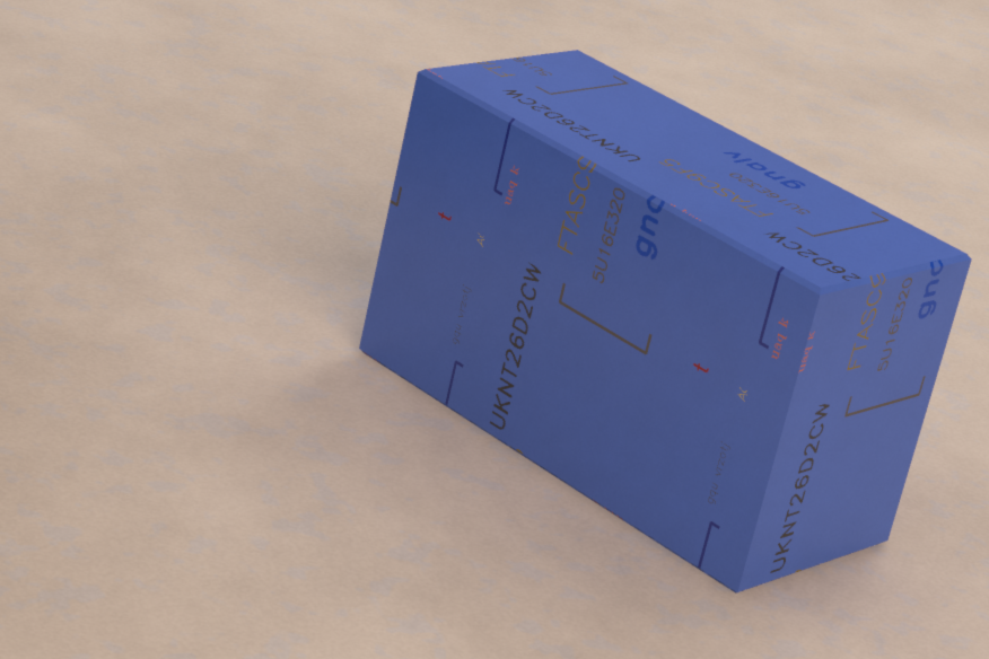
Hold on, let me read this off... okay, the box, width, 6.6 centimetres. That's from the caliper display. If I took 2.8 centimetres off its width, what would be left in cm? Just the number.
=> 3.8
